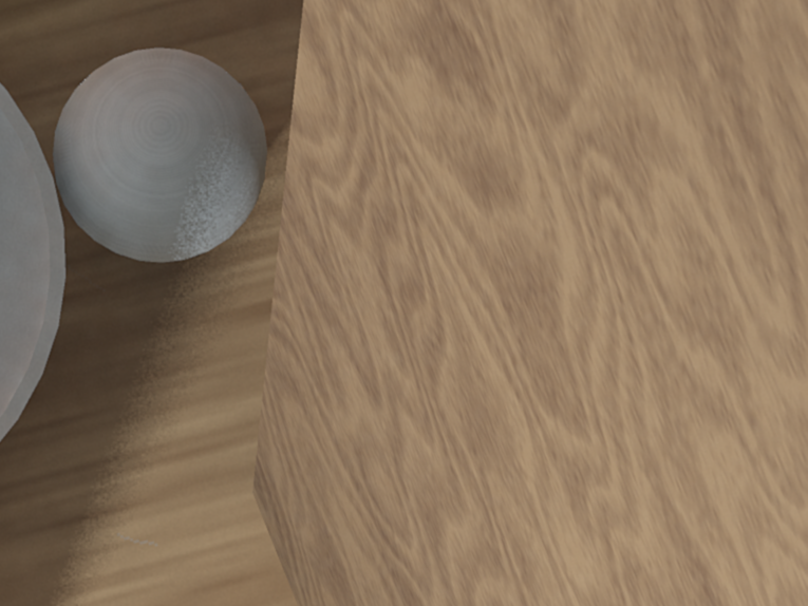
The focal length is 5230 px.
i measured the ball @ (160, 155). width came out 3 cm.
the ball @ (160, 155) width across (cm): 3
